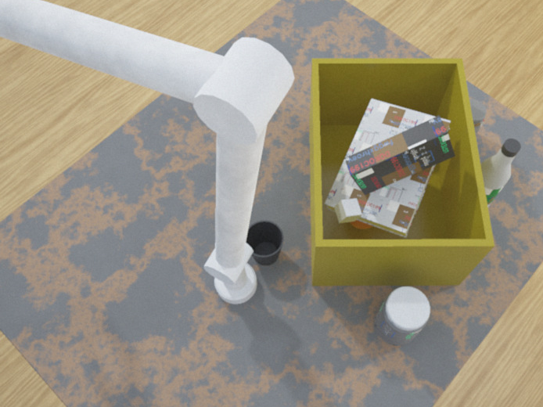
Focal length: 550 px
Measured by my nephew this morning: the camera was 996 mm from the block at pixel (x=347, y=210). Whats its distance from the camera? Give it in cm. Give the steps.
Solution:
Distance ≈ 99.6 cm (as stated)
There's nothing to calculate: the depth is 99.6 cm.
